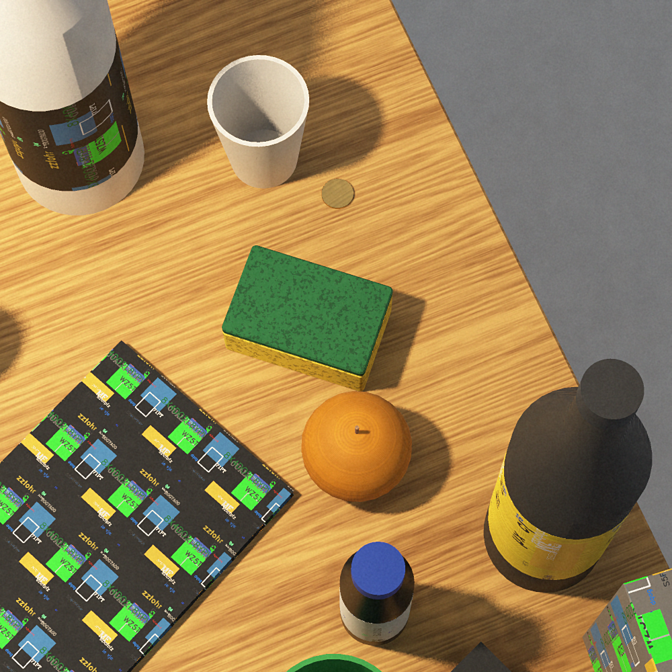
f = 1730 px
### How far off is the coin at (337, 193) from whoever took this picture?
117.3cm

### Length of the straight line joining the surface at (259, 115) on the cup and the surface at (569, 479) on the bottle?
40.3cm

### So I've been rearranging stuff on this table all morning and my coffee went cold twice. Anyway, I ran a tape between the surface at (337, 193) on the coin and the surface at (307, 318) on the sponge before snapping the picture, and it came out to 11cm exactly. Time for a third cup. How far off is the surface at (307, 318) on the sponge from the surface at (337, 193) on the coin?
11cm

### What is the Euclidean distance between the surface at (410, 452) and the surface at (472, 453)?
5.8cm

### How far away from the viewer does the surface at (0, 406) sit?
111.1cm

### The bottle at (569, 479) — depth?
87.2cm

